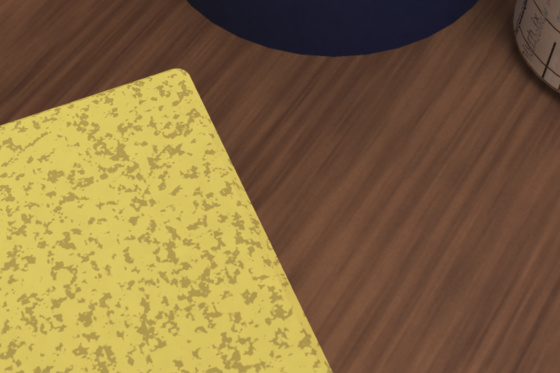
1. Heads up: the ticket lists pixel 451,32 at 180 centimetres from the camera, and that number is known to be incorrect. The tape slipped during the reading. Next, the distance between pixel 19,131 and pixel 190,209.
3.9 centimetres.
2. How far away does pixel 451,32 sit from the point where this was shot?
25.3 centimetres.
